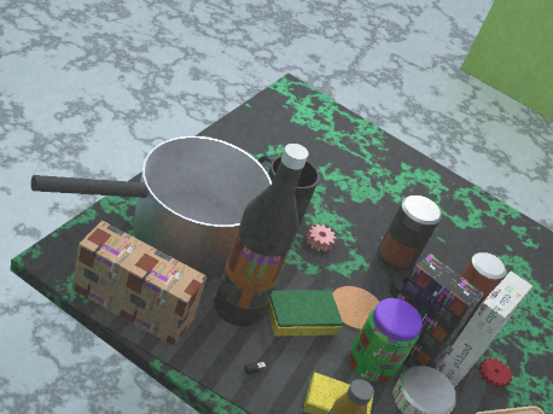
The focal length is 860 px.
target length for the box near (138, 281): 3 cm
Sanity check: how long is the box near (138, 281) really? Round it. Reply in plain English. About 18 cm.
